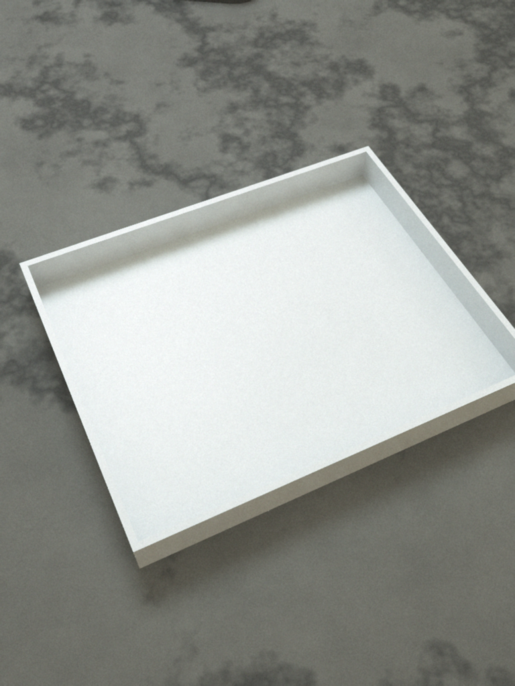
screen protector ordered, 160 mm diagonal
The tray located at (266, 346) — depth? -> approx. 427 mm
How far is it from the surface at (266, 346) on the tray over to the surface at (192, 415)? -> approx. 58 mm
